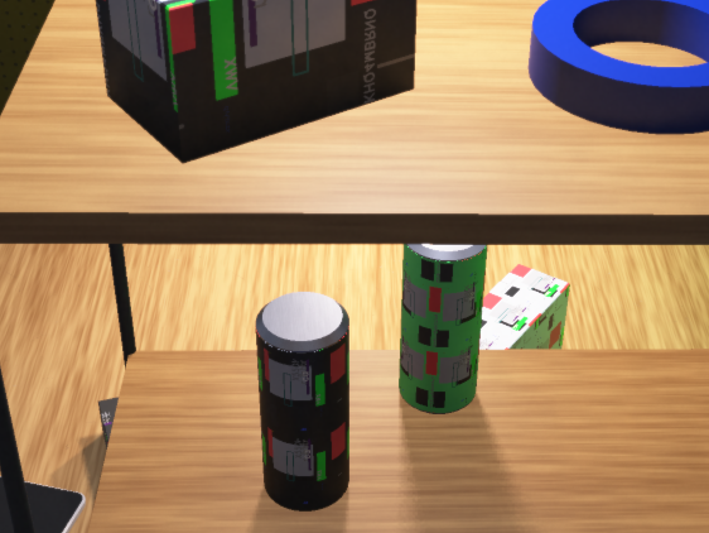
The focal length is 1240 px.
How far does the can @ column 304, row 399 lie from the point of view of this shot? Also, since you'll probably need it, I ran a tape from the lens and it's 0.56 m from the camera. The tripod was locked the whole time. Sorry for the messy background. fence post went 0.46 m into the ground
0.56 m

